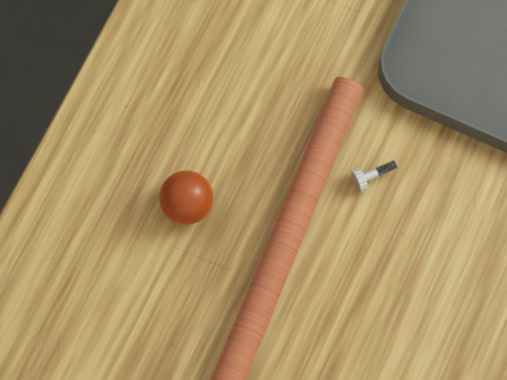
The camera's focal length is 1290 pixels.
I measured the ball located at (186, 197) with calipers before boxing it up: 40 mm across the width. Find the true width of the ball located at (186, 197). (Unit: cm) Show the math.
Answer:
Real size ≈ 4.0 cm (as stated)
Answer: 4.0 cm
